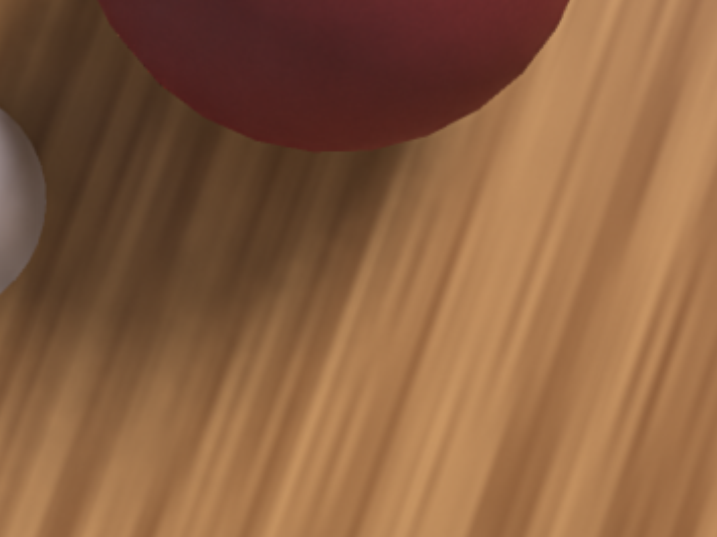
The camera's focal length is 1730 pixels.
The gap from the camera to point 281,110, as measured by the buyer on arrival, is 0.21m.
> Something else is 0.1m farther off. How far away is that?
That comes to 0.31m.
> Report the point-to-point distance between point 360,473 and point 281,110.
Straight line: 0.064m.
